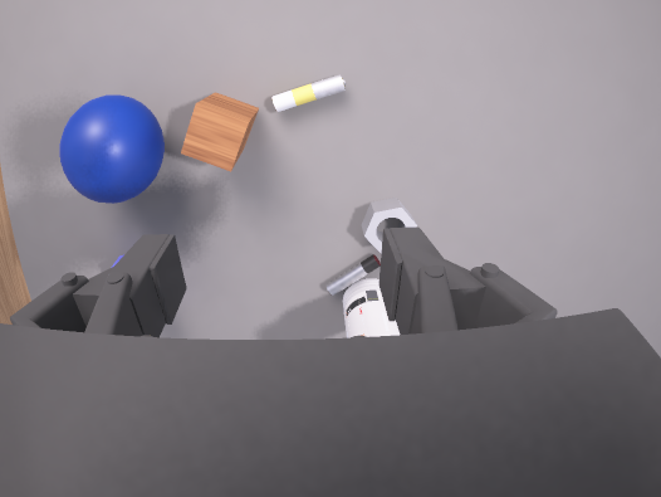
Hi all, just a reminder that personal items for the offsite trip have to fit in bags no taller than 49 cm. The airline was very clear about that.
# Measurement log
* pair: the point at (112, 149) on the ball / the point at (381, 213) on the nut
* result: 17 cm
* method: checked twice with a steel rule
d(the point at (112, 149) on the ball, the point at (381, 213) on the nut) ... 17 cm.
